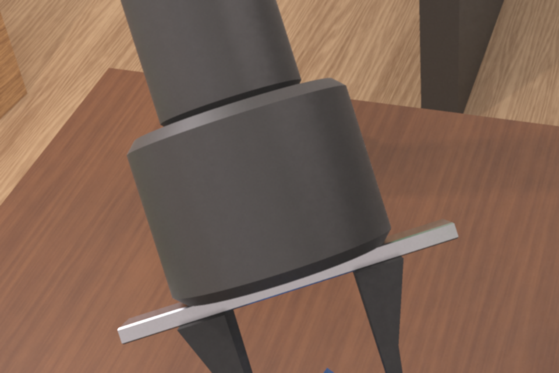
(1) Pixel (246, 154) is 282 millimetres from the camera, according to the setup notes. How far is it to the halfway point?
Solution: 141 millimetres
